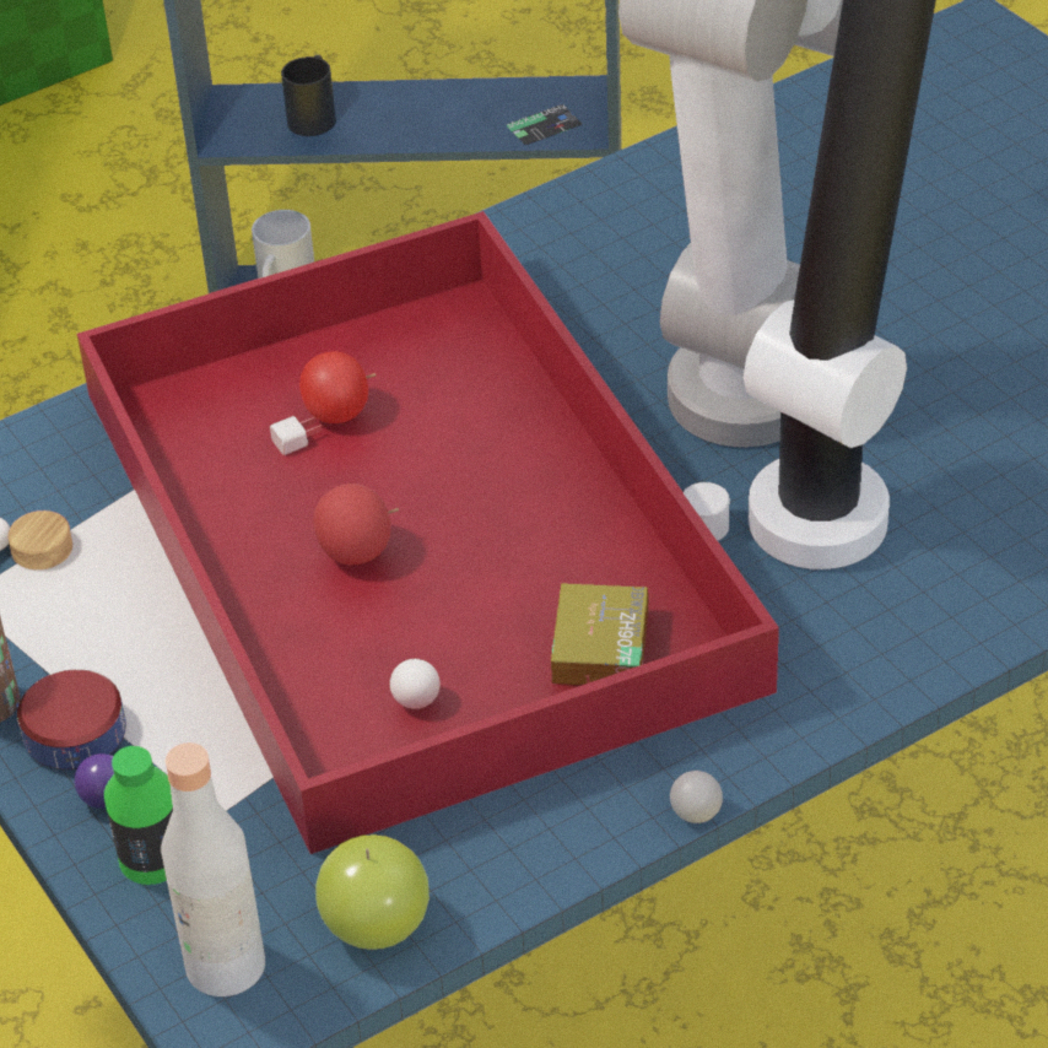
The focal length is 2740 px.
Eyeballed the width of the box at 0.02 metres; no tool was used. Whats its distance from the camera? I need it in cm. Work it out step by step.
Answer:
Real size ≈ 7.2 cm
Opposite edges: (555, 633), (644, 637)
Apparent size = sqrt((644 - 555)^2 + (637 - 633)^2) = 89 px
Depth = focal length * real size / apparent size = 2740 * 7.2 / 89 = 221.7 cm
